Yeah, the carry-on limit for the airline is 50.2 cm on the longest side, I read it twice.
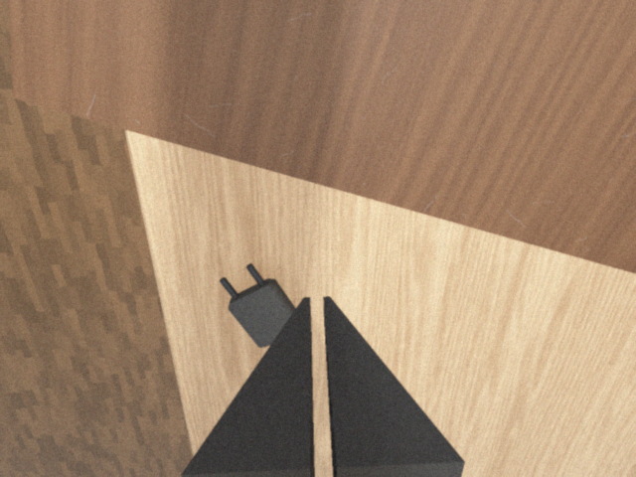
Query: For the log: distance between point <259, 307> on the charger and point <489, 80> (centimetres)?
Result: 17.5 cm.
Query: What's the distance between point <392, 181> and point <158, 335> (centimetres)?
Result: 138.3 cm.
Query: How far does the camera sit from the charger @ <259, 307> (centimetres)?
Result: 21.7 cm.
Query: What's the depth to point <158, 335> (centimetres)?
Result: 135.8 cm.
